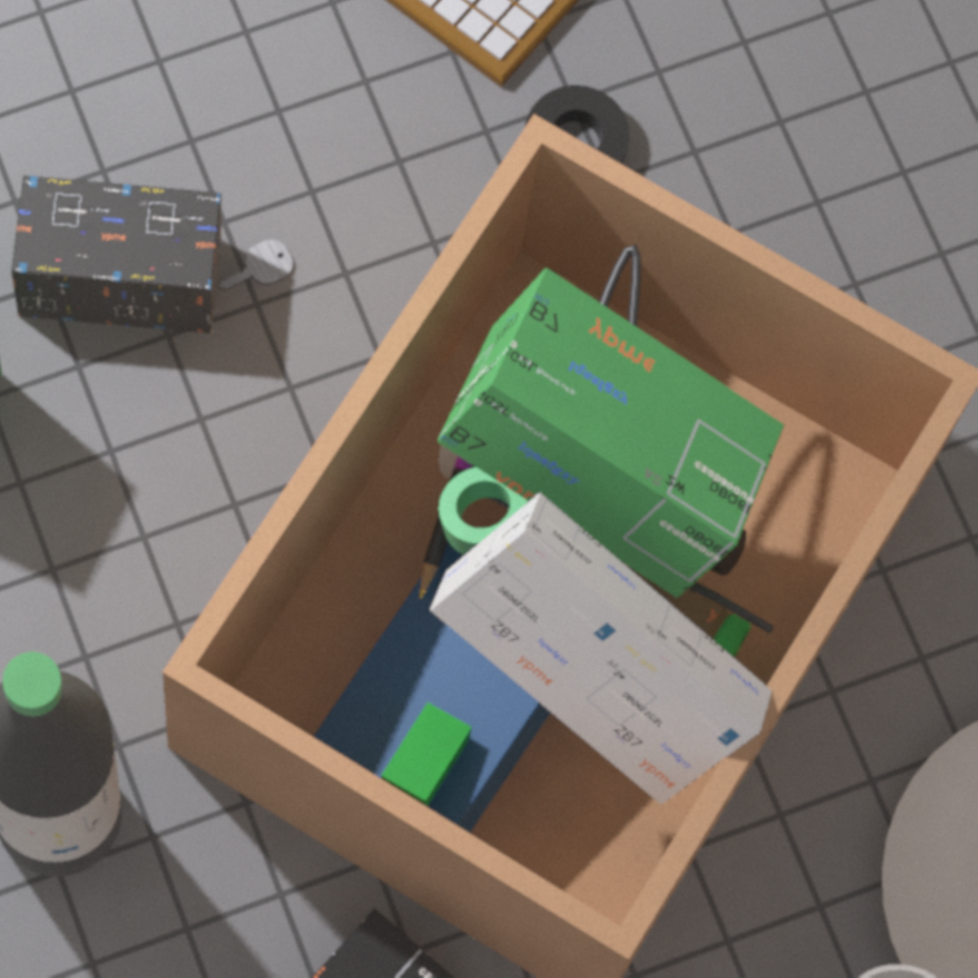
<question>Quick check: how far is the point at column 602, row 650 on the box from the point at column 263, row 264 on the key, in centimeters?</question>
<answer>41 centimetres</answer>
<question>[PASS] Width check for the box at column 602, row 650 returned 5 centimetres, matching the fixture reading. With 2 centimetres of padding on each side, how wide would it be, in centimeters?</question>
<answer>9 centimetres</answer>
